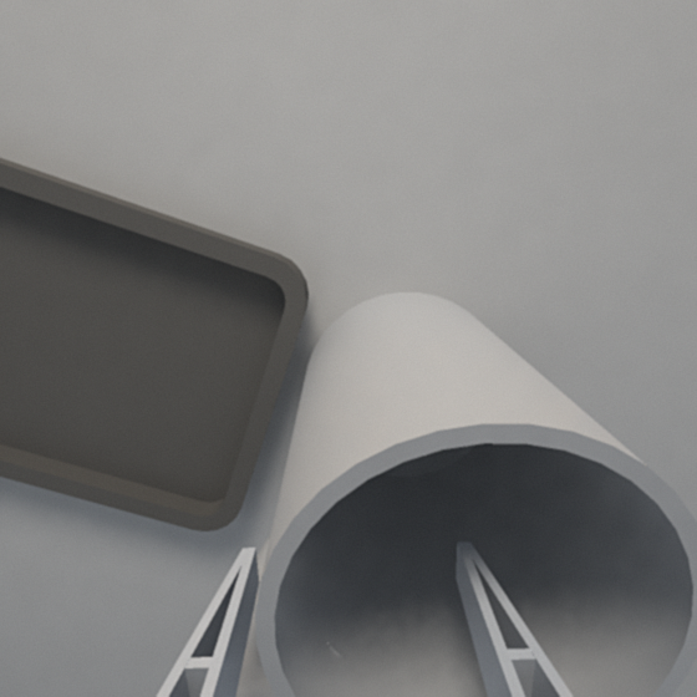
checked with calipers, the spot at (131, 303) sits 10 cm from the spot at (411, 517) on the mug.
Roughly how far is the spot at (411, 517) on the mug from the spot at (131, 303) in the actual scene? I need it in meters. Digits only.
0.1
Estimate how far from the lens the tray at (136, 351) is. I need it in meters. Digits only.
0.143
